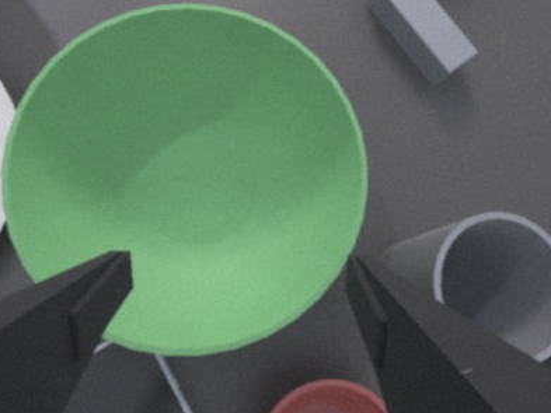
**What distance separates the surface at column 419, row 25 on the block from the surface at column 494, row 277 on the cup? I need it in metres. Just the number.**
0.171

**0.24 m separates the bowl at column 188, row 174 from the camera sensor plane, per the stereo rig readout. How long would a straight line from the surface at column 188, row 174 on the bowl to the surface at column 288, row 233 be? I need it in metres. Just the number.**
0.074

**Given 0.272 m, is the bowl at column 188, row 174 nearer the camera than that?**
Yes

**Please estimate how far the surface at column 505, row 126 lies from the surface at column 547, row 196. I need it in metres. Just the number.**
0.058

